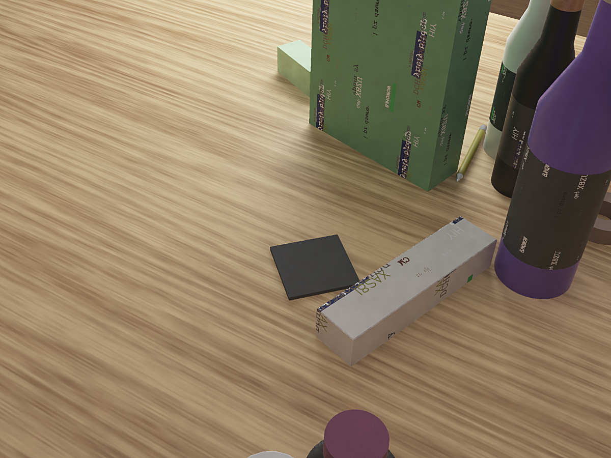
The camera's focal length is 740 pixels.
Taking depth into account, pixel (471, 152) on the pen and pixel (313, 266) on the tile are 26.3 centimetres apart.
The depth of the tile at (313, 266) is 72.1 centimetres.
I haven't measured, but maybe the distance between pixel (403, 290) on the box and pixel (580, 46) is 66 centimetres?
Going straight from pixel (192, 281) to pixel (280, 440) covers 19.4 centimetres.
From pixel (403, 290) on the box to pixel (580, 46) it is 61.6 centimetres.
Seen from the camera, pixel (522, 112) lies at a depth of 74.6 centimetres.
